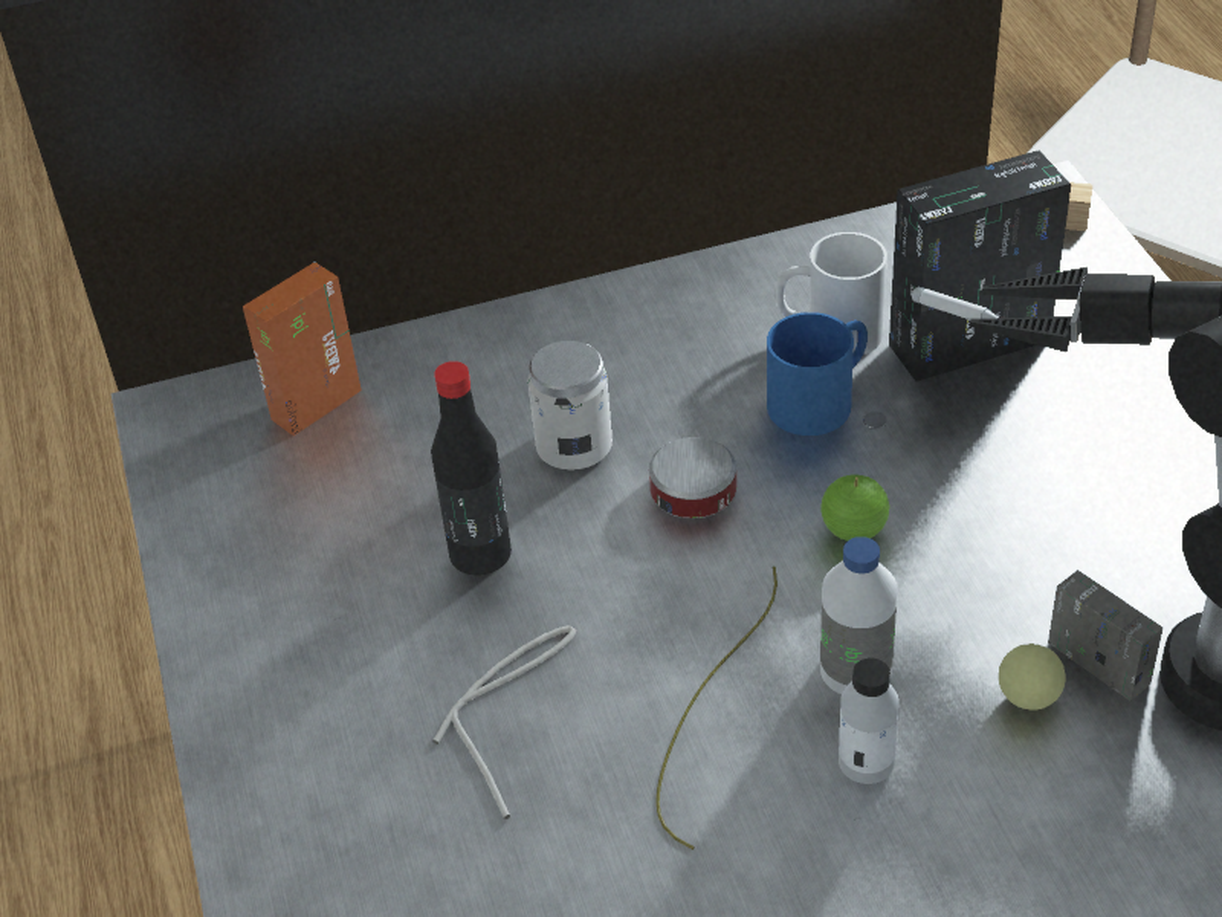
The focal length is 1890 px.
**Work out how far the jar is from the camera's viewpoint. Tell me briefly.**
1.82m.

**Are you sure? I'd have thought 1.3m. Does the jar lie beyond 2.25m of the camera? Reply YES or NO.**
NO

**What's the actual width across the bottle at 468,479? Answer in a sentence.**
I'd put it at 0.06m.

